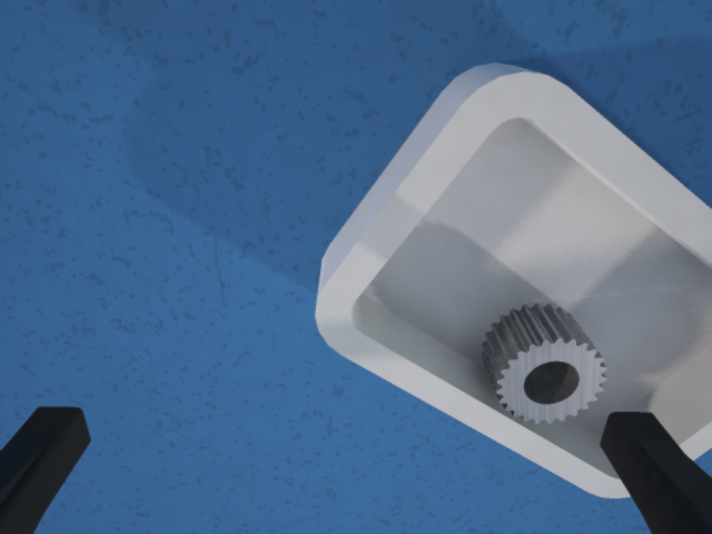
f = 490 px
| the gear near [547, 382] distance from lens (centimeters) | 13 |
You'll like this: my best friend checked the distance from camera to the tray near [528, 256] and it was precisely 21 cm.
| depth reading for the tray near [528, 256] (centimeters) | 21 |
